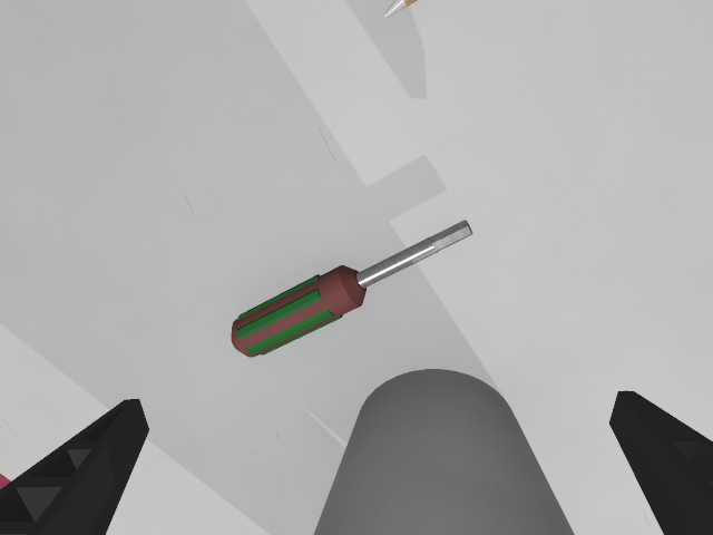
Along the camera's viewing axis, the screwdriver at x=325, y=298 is 12.8 cm out.
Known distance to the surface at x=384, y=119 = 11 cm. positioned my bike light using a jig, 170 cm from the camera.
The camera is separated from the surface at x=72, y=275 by 13.7 cm.
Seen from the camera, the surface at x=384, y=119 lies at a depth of 11 cm.
